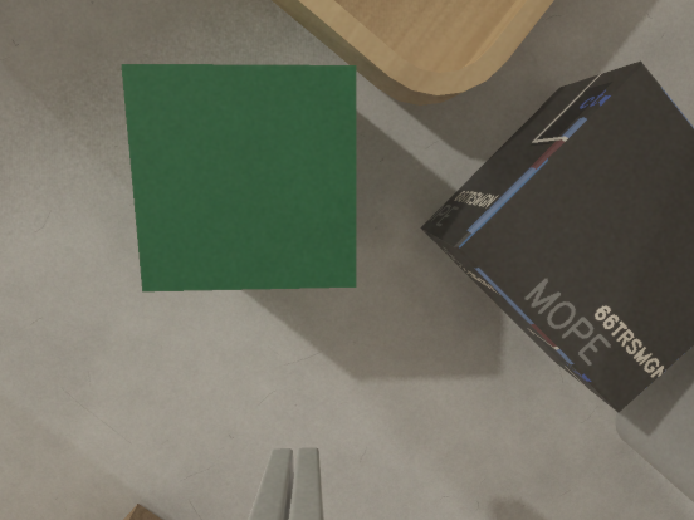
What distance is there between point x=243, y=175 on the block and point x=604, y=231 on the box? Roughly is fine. 10 centimetres
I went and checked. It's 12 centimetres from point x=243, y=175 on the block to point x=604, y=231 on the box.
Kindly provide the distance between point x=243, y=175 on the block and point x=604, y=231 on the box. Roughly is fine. 12 centimetres
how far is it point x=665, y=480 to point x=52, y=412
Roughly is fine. 30 centimetres
